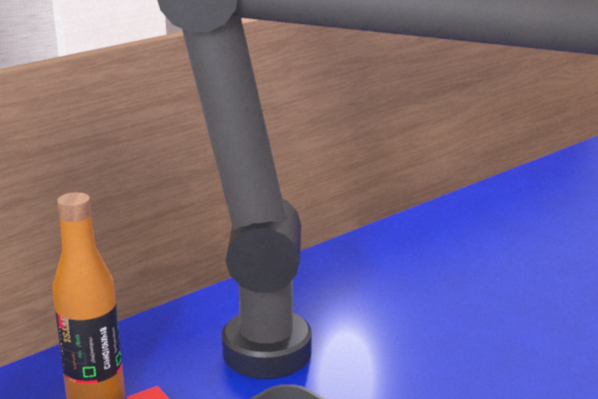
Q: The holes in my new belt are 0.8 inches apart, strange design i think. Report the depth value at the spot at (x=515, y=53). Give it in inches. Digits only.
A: 71.9
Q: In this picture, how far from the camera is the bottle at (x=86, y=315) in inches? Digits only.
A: 37.9
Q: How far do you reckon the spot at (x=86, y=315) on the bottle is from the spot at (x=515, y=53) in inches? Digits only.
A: 44.2
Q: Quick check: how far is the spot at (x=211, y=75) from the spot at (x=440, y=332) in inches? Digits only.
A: 16.6
